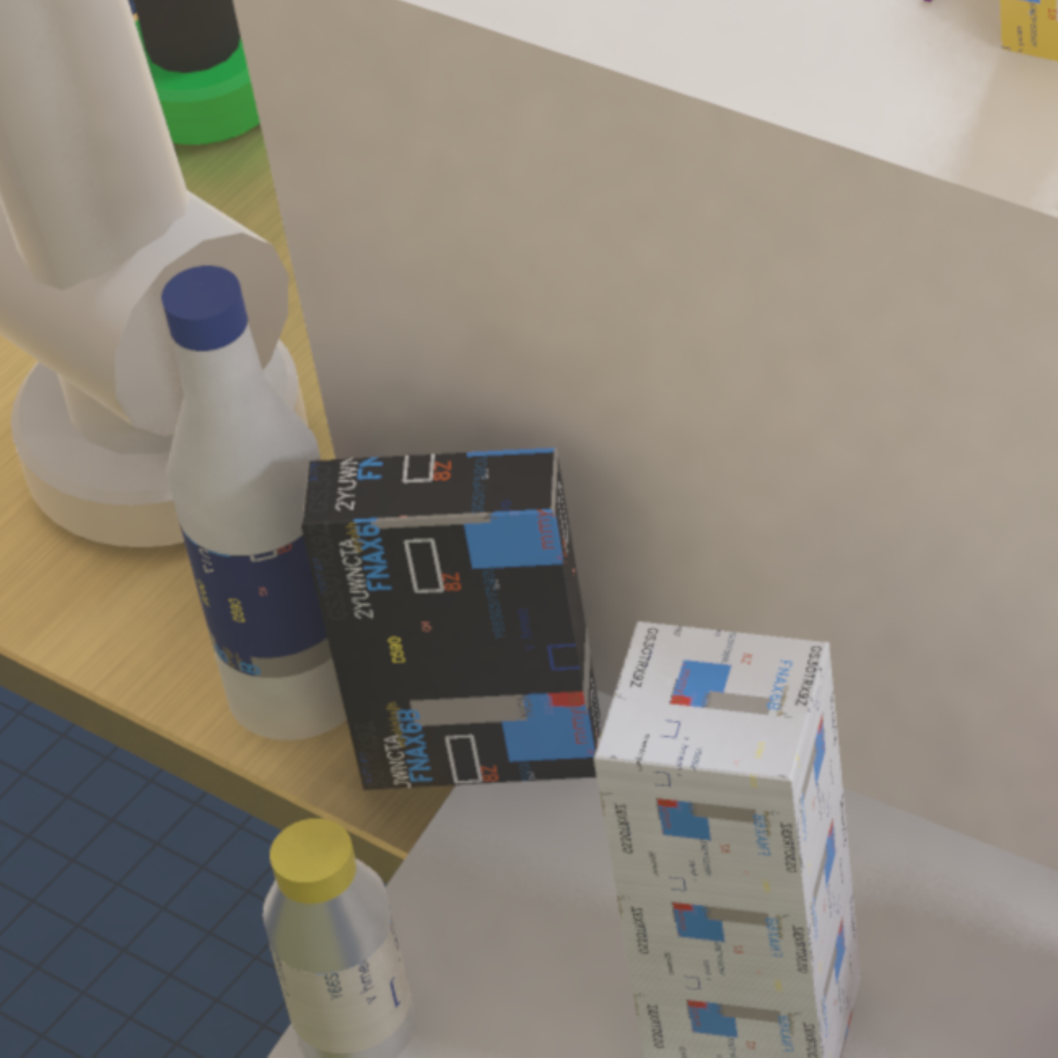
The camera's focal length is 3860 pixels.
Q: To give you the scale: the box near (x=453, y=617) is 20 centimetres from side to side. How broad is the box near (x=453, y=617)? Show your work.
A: Real size = 20.0 cm, as given
Answer: 20.0 cm
